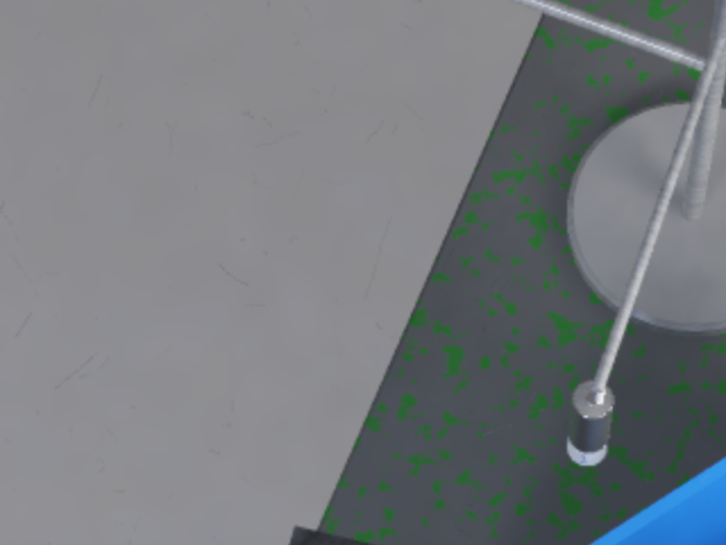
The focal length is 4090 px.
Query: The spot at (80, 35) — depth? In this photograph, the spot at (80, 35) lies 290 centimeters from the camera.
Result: The camera is 290 centimeters from the spot at (80, 35).
